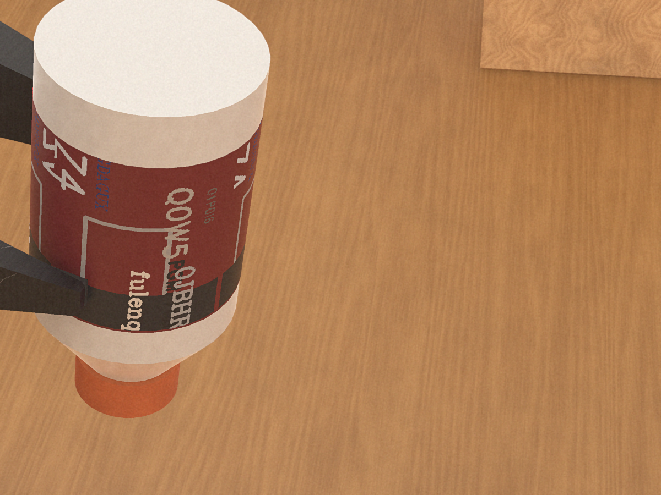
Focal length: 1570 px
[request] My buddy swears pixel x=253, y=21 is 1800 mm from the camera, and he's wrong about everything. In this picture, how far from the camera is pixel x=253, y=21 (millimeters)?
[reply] 2042 mm
